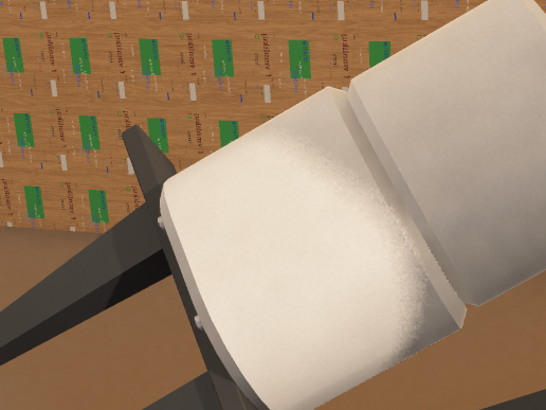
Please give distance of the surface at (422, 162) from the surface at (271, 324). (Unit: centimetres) approx. 5.4 centimeters
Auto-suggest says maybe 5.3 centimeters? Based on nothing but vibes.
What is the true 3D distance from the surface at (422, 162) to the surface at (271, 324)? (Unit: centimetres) approx. 5.4 centimeters
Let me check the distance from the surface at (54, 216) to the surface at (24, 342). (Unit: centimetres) approx. 304.3 centimeters
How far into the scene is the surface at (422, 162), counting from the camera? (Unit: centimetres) approx. 29.1 centimeters
